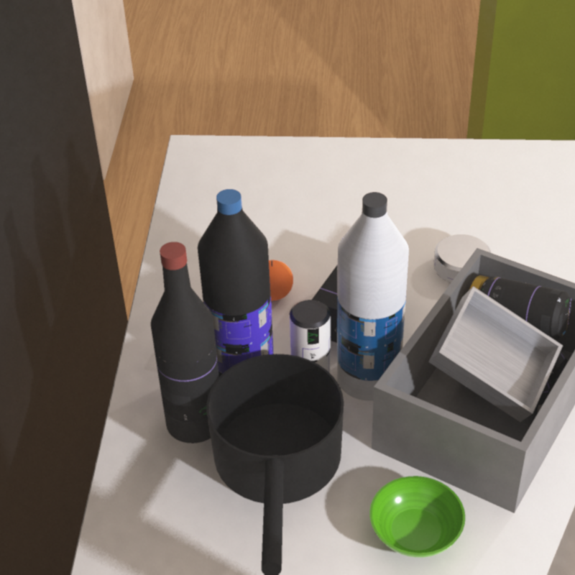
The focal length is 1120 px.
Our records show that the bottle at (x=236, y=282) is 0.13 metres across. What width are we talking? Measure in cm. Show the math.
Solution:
Actual size ≈ 13.0 cm (given)
No estimate is needed, so the answer is 13.0 cm.
